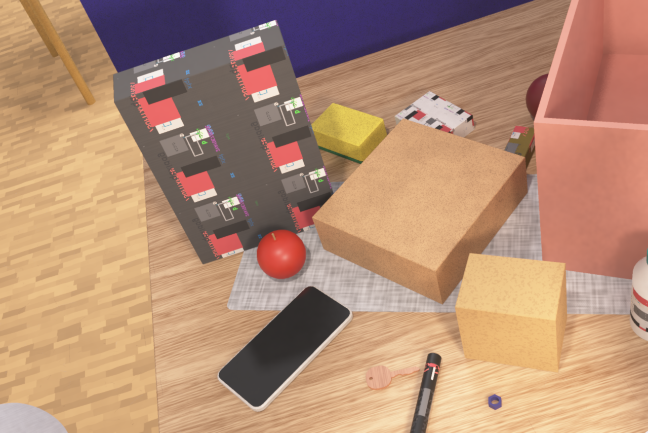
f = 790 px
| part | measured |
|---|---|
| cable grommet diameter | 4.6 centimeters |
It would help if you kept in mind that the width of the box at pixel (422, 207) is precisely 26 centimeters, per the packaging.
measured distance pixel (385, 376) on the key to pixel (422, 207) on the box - 27.9 centimeters
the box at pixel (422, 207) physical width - 26 centimeters
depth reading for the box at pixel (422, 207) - 127.6 centimeters
